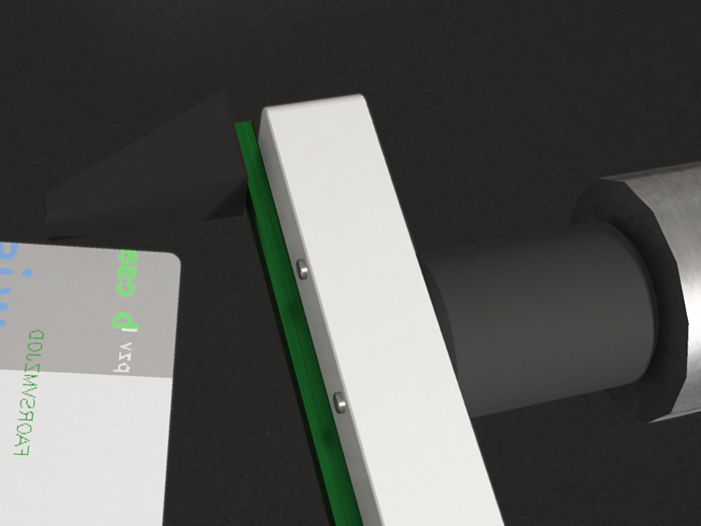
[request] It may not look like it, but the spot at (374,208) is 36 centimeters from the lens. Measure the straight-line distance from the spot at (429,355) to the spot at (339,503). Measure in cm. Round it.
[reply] Around 5 centimeters.
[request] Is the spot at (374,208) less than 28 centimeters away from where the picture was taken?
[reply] No.
